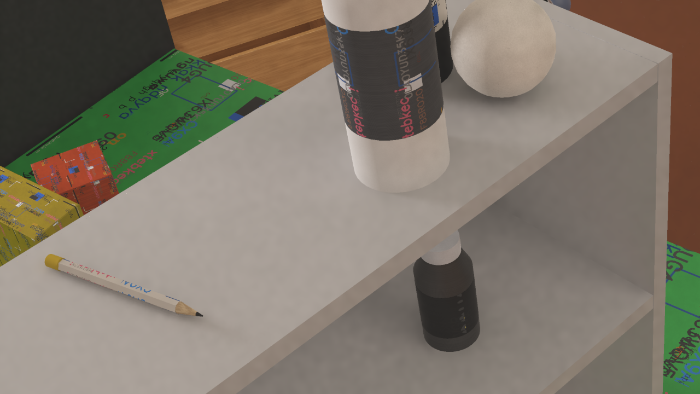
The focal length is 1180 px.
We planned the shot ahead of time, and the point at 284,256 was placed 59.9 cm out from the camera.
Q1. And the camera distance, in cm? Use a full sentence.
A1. The point at 284,256 sits 59.9 centimetres from the camera.

